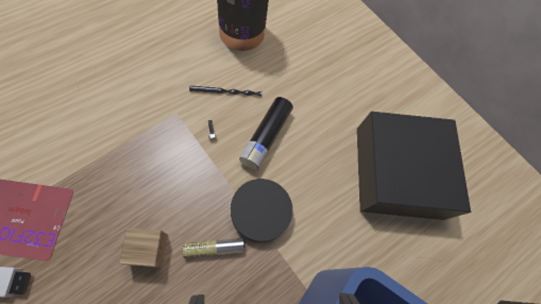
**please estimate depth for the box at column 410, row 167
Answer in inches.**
about 9.2 inches

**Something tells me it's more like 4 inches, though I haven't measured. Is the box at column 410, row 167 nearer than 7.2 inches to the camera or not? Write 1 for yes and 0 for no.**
0

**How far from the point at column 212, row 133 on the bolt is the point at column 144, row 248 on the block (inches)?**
about 4.2 inches

